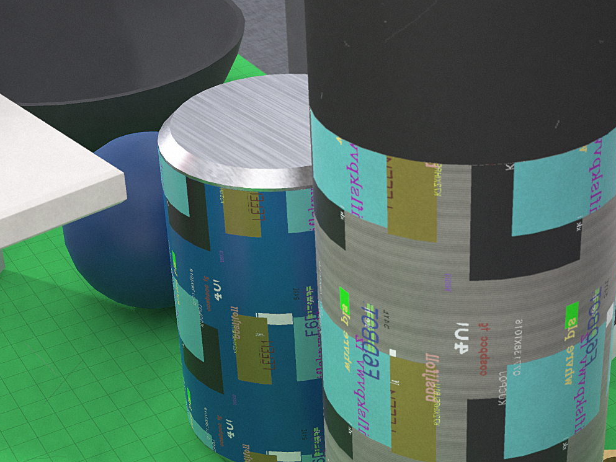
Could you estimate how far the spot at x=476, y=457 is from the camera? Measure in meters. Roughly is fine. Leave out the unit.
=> 0.33
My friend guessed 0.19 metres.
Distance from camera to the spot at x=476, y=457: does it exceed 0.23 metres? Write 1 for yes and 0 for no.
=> 1
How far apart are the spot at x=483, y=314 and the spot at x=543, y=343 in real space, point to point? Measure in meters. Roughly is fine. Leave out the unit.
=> 0.02
